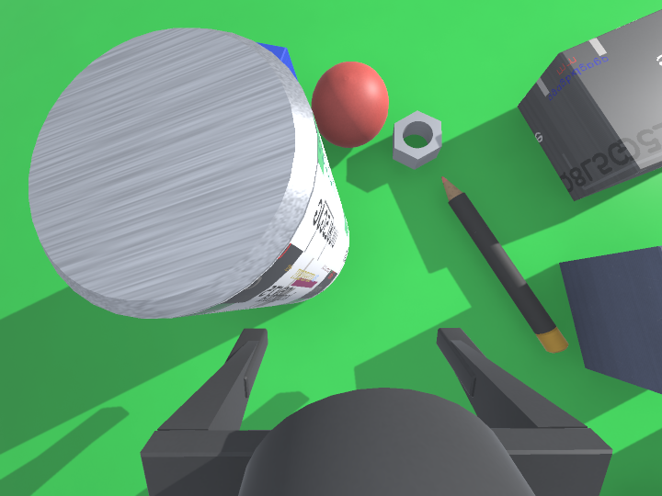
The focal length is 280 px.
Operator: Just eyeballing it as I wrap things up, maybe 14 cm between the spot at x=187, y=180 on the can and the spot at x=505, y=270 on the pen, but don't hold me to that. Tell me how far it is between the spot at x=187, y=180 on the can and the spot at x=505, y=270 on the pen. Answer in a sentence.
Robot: The vector from the spot at x=187, y=180 on the can to the spot at x=505, y=270 on the pen has a length of 15 cm.
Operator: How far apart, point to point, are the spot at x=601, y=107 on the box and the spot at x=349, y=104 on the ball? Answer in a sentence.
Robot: The direct distance between the spot at x=601, y=107 on the box and the spot at x=349, y=104 on the ball works out to 11 cm.
